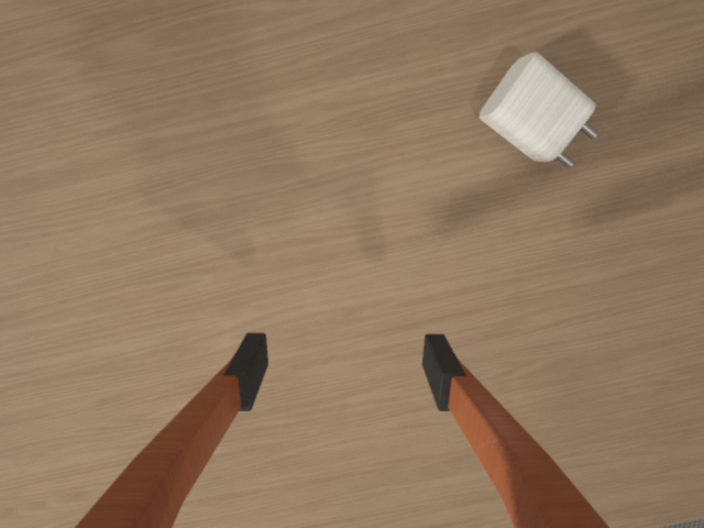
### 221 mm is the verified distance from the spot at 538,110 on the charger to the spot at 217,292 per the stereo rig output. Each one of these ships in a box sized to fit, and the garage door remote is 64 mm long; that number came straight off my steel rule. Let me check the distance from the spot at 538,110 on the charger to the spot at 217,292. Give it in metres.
I'll go with the given 0.221 meters.

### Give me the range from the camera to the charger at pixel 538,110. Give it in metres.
0.17 meters from the camera.

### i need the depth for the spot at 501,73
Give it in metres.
That's 0.185 meters.

